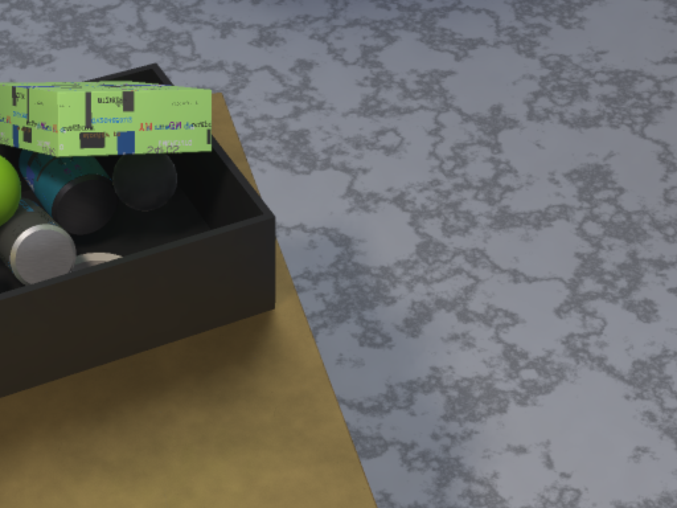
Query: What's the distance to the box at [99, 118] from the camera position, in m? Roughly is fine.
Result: Approximately 1.5 meters.
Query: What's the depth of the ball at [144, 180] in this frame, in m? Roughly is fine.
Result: About 1.6 meters.
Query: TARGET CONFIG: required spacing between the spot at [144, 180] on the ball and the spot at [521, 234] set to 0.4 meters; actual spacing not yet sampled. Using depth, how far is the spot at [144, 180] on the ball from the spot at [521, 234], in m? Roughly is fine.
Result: approx 1.2 meters
